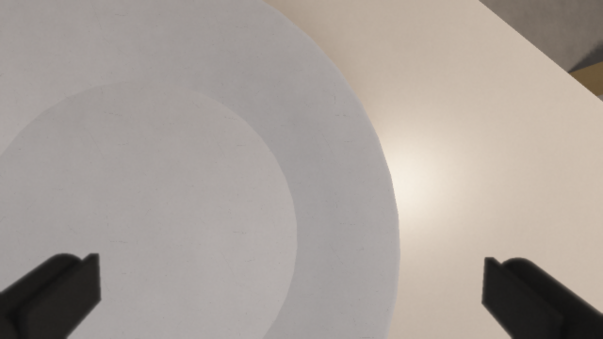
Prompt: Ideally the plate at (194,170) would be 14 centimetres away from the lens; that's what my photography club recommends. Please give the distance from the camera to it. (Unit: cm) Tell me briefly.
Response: 27.7 cm.

